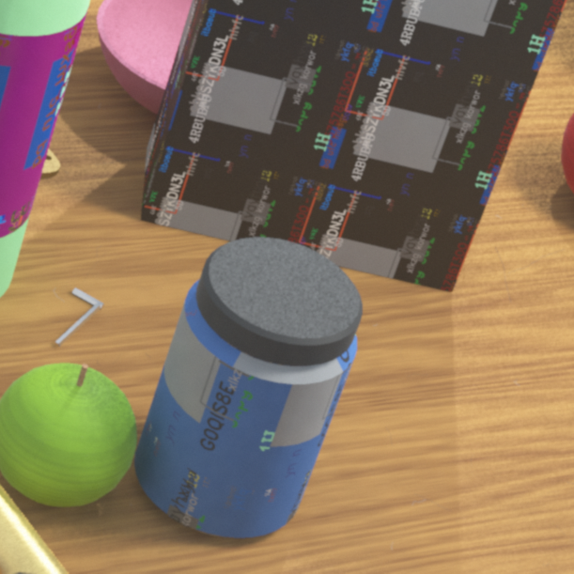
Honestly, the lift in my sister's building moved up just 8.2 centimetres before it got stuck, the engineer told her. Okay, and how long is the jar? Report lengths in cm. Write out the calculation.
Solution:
Distance ≈ 123.0 cm
Opposite edges: (202, 531), (297, 244)
Size in the image = sqrt((297 - 202)^2 + (531 - 244)^2) = 302 px
Focal length ≈ 2990 px
Real size = distance * size in the image / focal length = 123.0 * 302 / 2990 = 12.4 cm
